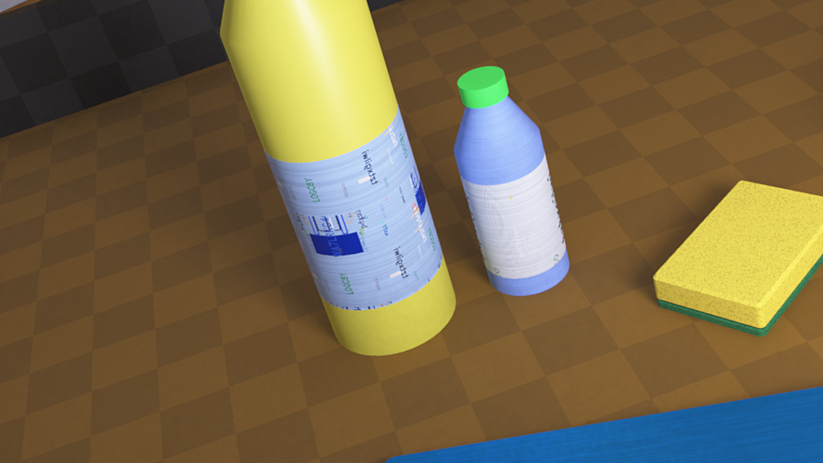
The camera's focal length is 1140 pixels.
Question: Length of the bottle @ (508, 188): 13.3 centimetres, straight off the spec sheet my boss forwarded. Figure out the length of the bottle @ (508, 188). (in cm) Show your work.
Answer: True size = 13.3 cm (as stated)
So the length is 13.3 cm.
